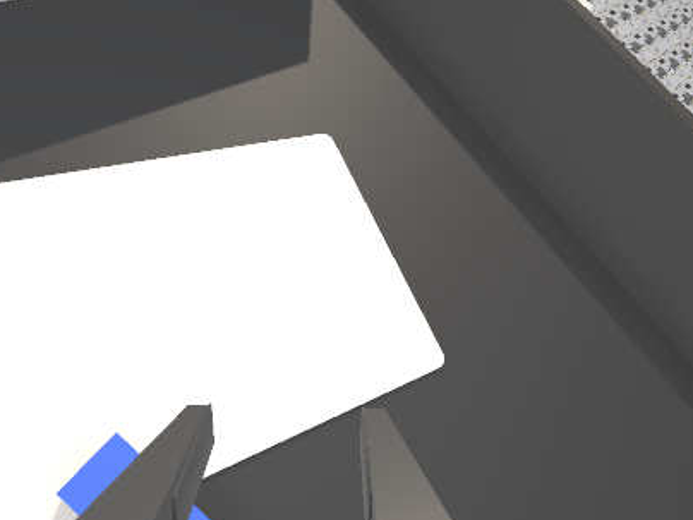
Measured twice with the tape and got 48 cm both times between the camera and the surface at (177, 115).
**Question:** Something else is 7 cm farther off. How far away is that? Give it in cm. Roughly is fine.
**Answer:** 55

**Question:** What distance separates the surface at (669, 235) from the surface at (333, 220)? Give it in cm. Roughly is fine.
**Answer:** 36

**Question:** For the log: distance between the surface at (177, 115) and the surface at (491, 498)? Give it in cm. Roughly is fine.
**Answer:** 45

